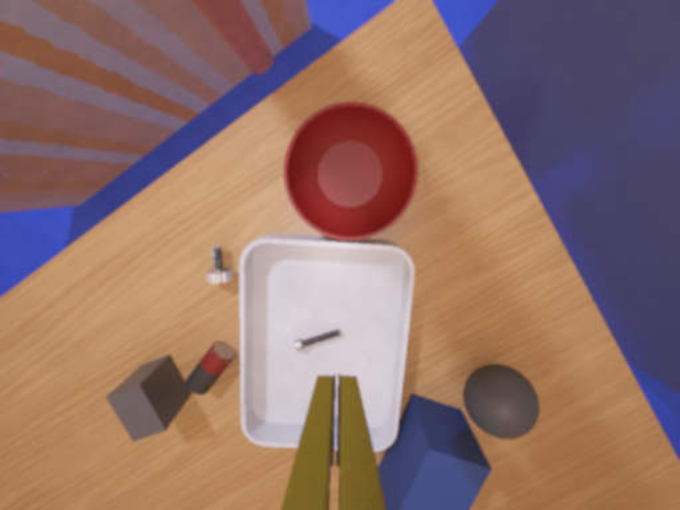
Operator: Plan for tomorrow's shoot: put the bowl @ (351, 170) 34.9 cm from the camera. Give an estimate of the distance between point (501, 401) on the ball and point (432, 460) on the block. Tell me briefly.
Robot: 7.9 cm or so.
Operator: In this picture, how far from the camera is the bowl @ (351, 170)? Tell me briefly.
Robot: 30.6 cm, roughly.
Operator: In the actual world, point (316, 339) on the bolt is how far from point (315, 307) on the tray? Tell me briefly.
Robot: Just about 3.2 cm.
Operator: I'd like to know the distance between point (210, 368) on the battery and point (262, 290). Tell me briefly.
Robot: Just about 9.1 cm.
